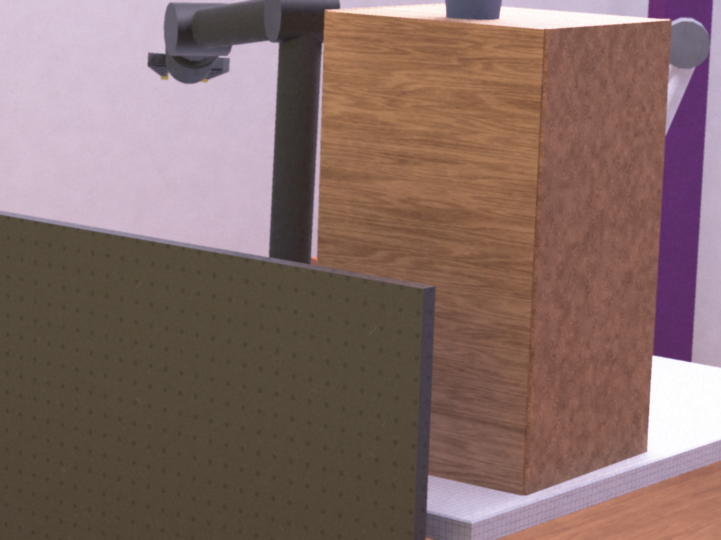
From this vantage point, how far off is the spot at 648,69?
around 2.61 m
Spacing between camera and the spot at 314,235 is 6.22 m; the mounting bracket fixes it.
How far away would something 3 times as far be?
18.66 m
